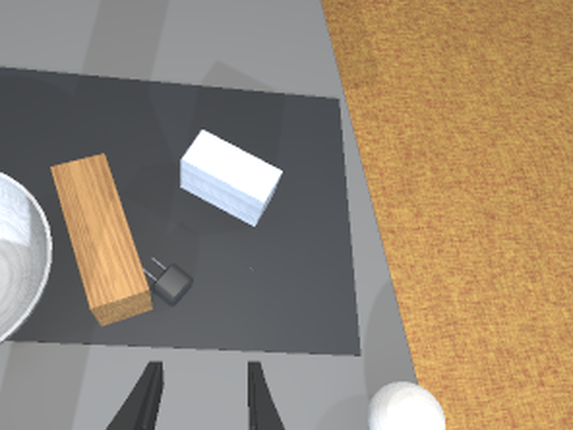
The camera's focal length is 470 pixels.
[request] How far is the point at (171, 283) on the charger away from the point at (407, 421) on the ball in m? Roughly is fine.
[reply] About 0.21 meters apart.
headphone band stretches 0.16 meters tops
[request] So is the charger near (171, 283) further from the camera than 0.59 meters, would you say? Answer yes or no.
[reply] no
